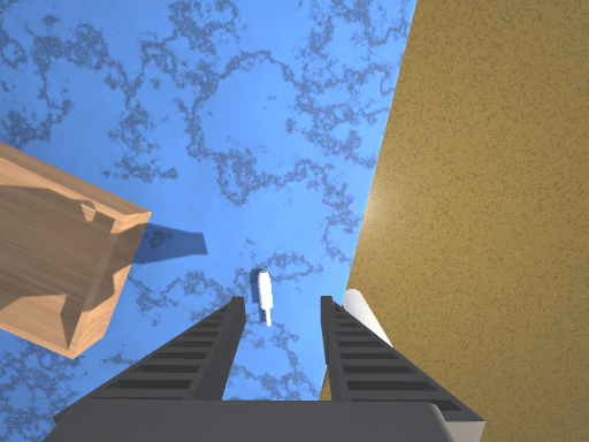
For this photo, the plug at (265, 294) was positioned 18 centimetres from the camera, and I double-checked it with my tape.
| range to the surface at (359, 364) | 6.7 centimetres |
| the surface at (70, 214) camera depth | 18.2 centimetres |
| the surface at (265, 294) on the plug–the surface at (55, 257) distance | 18.2 centimetres |
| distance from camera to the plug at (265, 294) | 18 centimetres |
